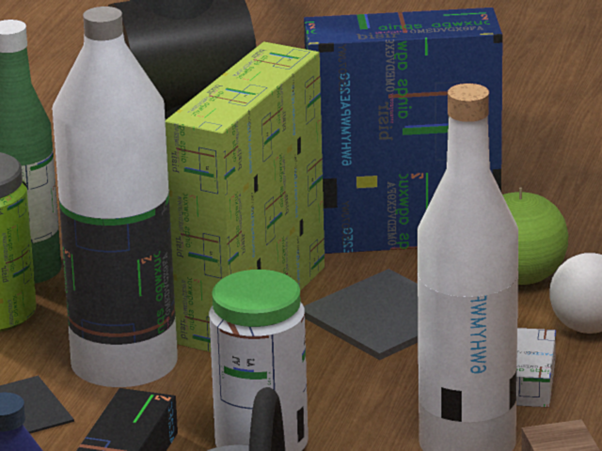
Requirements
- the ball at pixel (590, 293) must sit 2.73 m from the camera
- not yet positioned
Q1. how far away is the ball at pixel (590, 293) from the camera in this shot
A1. approx. 2.31 m

